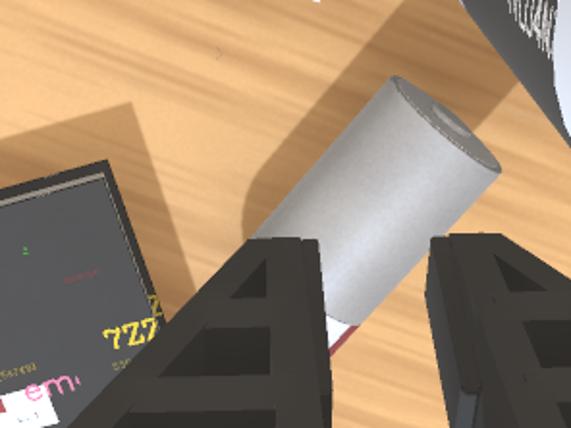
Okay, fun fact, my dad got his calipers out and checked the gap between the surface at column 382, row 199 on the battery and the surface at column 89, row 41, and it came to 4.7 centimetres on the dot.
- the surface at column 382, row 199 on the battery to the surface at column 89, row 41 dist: 4.7 centimetres.
